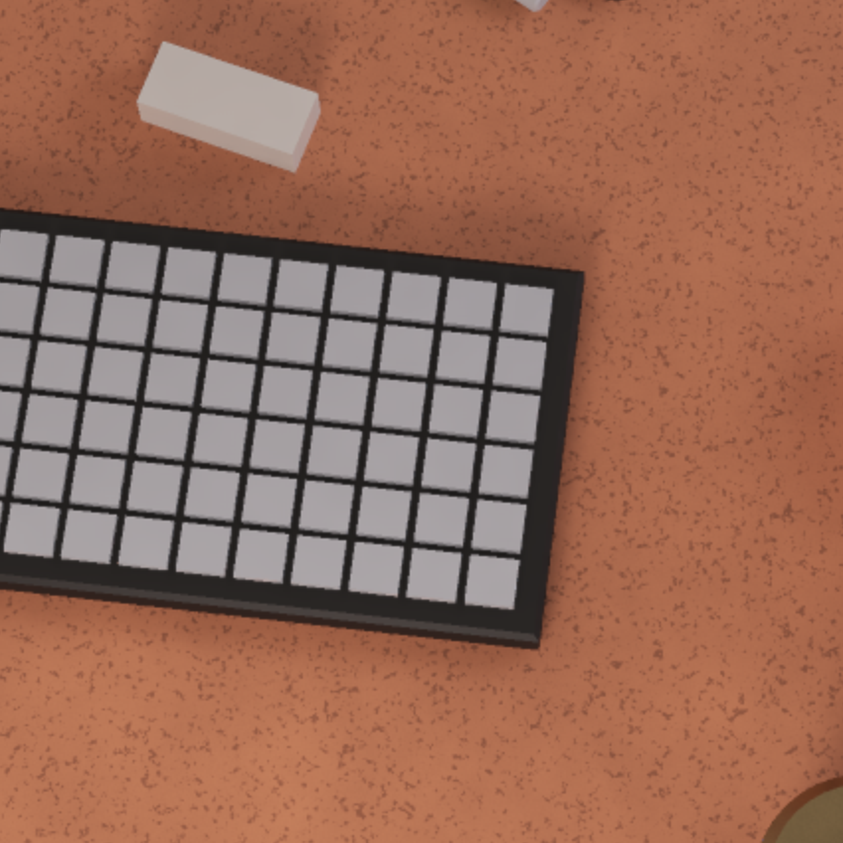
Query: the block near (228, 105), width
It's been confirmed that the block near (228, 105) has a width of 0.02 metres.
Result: 0.02 metres
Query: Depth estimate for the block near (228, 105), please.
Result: 0.99 metres
